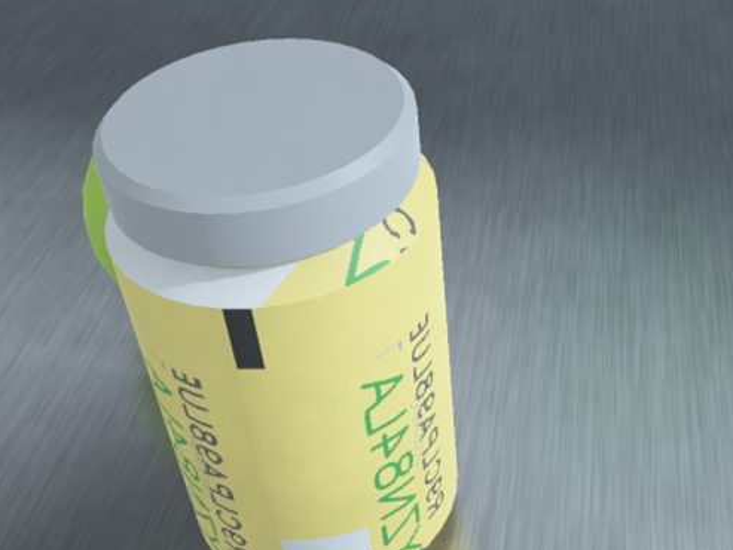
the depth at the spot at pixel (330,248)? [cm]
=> 17.6
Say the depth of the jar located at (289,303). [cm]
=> 17.7
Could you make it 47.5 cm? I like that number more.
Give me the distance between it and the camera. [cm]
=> 17.7
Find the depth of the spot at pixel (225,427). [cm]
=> 19.9
